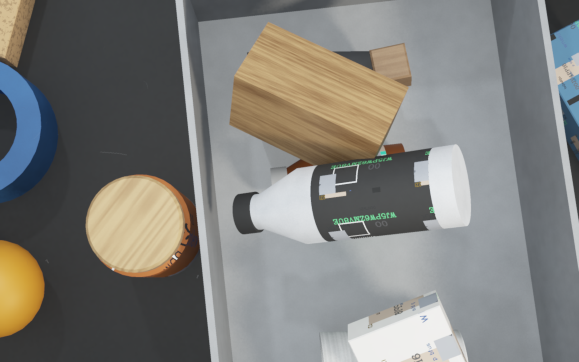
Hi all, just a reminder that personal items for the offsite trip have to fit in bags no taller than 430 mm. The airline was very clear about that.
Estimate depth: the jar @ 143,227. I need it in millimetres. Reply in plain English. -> Approximately 569mm.
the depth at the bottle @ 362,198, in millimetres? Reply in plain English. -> I'd say 548mm.
